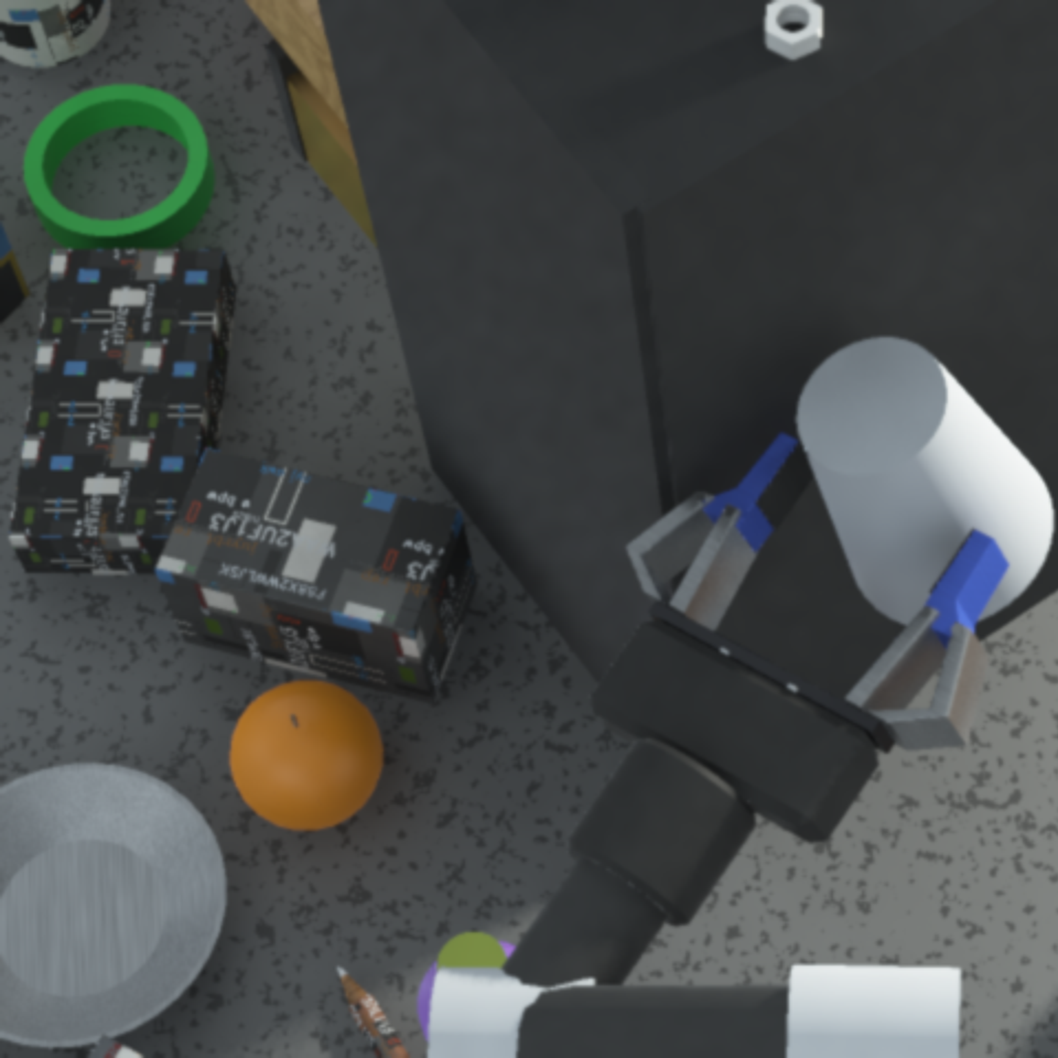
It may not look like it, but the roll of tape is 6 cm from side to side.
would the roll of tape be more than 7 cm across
no
